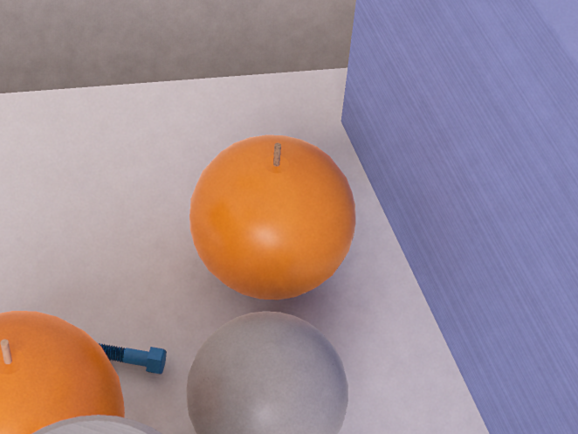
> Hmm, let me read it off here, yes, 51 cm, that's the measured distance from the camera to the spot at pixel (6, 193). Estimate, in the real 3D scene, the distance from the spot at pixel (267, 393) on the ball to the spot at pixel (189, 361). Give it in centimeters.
7.6 cm
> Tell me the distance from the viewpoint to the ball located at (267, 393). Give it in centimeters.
39.1 cm
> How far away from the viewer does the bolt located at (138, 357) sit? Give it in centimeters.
45.1 cm
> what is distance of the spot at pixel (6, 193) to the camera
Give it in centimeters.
51 cm
